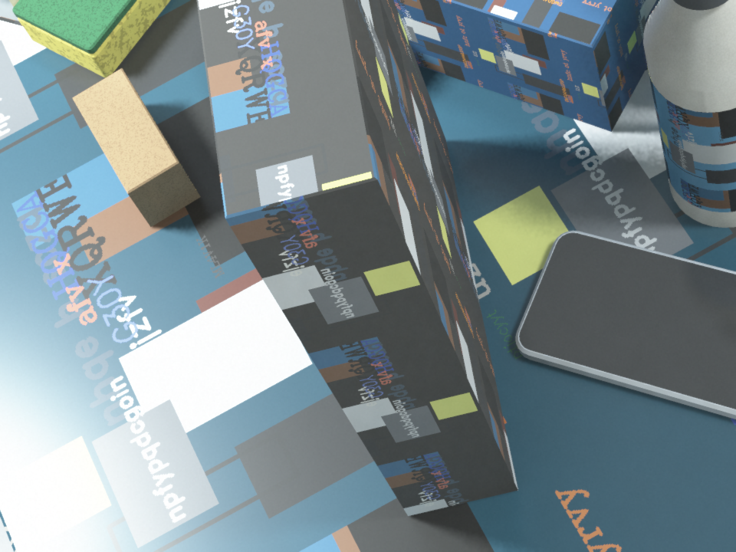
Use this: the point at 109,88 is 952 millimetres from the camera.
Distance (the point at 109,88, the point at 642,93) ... 269 millimetres
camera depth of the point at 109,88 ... 952 millimetres
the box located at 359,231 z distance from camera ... 625 millimetres
